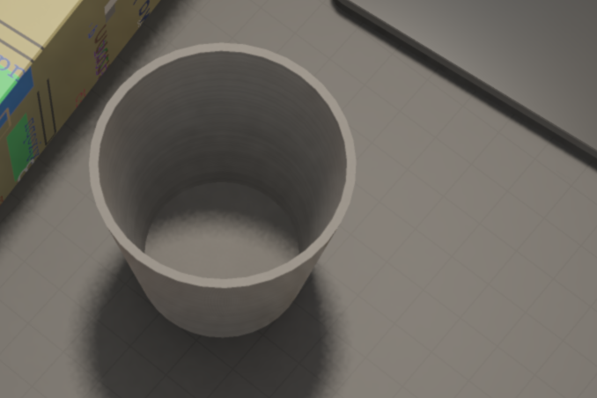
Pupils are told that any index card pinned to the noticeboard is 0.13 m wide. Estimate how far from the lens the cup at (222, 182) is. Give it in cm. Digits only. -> 87.6
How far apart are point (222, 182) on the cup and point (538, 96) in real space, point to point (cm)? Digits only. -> 12.1
